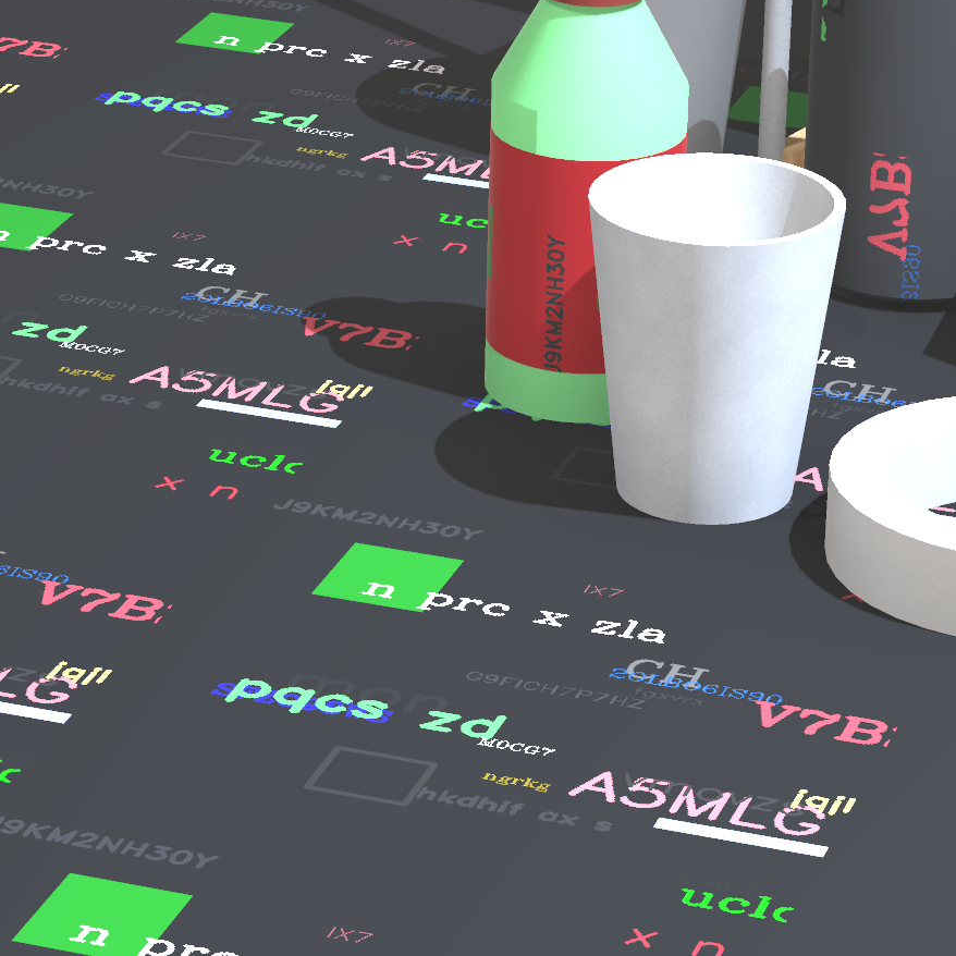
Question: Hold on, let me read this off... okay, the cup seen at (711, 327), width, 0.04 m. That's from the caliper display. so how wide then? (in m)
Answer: 0.04

